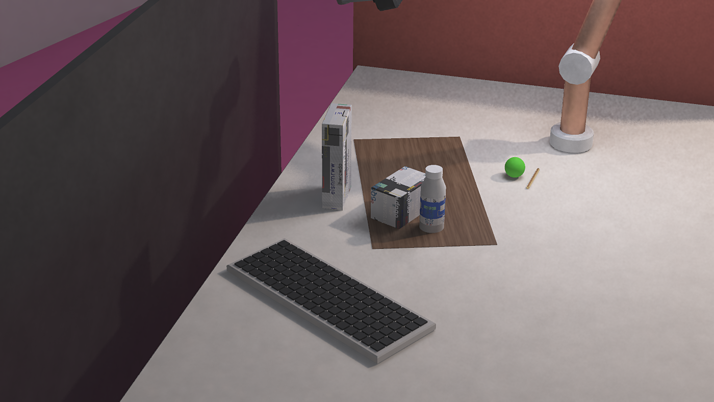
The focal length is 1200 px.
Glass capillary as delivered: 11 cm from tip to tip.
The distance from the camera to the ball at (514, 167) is 230 cm.
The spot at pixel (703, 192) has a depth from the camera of 228 cm.
